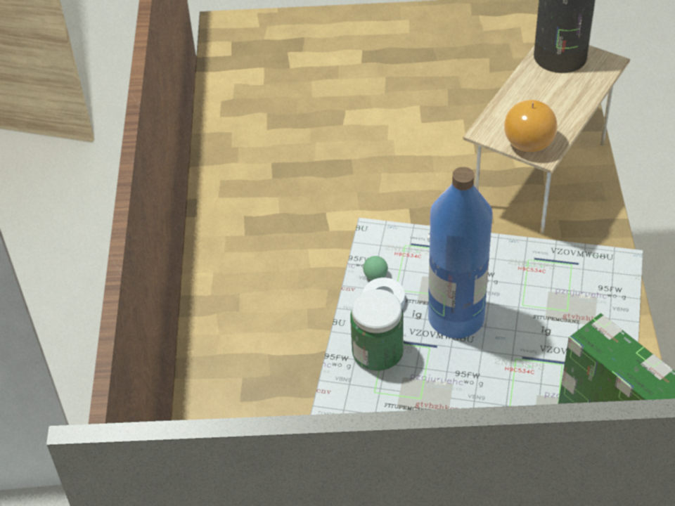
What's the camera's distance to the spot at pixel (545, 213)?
It's about 6.8 ft away.
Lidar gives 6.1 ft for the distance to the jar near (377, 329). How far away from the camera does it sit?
6.1 ft.
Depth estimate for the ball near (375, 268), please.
It's 6.6 ft away.
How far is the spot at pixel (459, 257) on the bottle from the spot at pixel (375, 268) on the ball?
0.7 ft
